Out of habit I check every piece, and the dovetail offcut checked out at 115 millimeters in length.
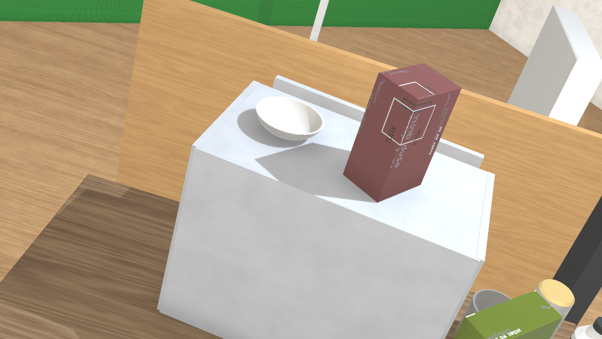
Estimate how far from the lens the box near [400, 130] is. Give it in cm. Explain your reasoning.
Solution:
Actual size ~ 19.3 cm
Edge pixels: (370, 197), (426, 65)
Size in the image = sqrt((426 - 370)**2 + (197 - 65)**2) = 143 px
Focal length ~ 710 px
Depth = focal length * actual size / size in the image = 710 * 19.3 / 143 = 95.8 cm
